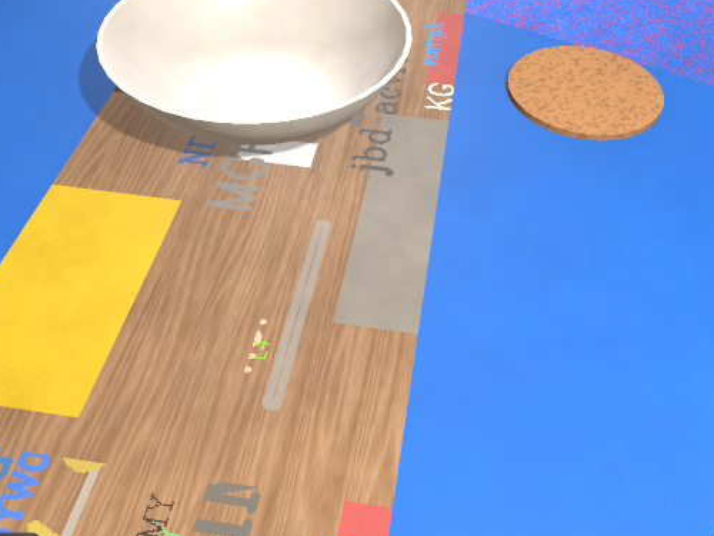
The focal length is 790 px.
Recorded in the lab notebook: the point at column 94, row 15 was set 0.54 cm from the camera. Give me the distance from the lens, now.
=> I think there's been a mix-up: it looks like 0.54 metres, not 0.54 cm.
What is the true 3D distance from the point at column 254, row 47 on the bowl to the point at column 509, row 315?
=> 0.25 metres
